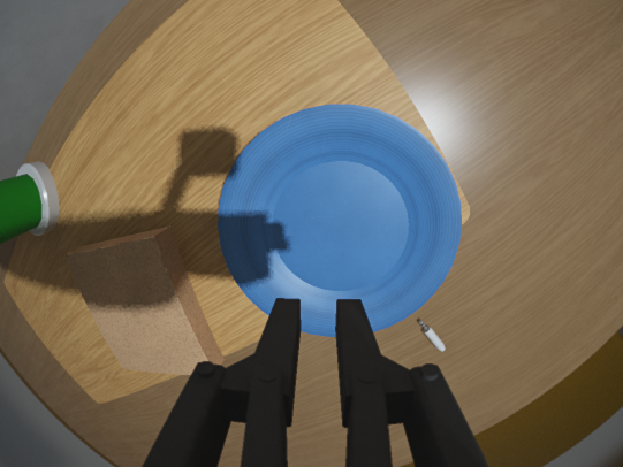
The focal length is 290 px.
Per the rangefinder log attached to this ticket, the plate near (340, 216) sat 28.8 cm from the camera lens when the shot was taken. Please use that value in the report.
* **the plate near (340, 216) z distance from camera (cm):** 28.8
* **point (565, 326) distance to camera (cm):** 32.8
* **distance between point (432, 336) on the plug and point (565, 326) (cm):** 27
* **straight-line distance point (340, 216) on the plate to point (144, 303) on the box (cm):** 25.7
